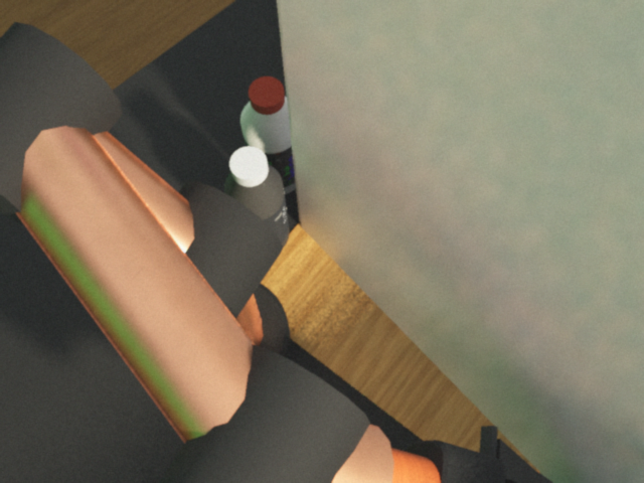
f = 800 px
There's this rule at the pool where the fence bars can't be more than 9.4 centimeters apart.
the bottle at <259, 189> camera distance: 66.4 centimeters
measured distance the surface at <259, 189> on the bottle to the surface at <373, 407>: 22.5 centimeters
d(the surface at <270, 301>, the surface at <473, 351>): 19.6 centimeters
